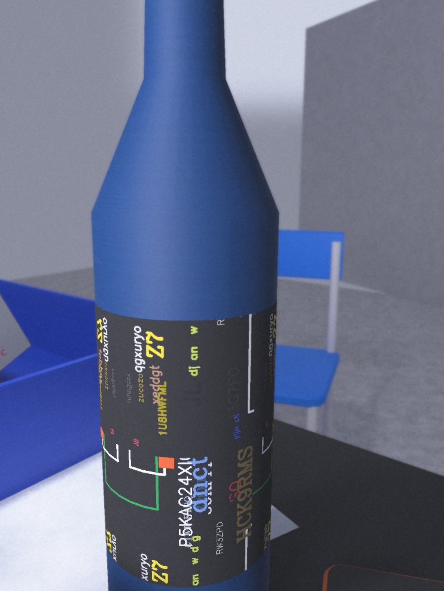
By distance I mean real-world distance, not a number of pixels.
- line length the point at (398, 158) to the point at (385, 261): 89.4 centimetres
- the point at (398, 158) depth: 452.2 centimetres
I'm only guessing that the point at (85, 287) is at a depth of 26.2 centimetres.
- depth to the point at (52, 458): 36.4 centimetres
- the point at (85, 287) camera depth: 500.6 centimetres
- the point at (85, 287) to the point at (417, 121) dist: 321.3 centimetres
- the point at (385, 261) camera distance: 478 centimetres
